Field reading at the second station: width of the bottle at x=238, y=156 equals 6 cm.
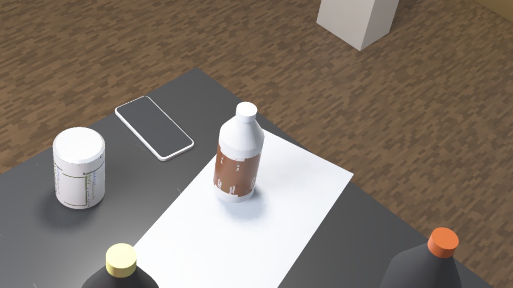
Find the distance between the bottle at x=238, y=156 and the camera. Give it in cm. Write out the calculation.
Physical size = 6.0 cm (as stated)
Edges: (217, 148), (260, 156)
Apparent size = sqrt((260 - 217)^2 + (156 - 148)^2) = 44 px
Focal length ≈ 790 px
Depth = focal length * physical size / apparent size = 790 * 6.0 / 44 = 107.7 cm
